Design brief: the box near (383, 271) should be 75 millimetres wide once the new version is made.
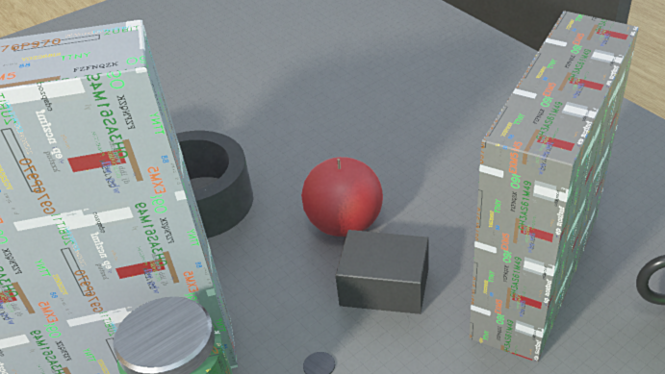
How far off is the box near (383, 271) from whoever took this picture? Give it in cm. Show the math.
Real span ≈ 7.4 cm
Opposite edges: (338, 267), (427, 275)
Span in the image = sqrt((427 - 338)^2 + (275 - 267)^2) = 89 px
Focal length ≈ 760 px
Distance from the camera = focal length * real span / span in the image = 760 * 7.4 / 89 = 63.2 cm
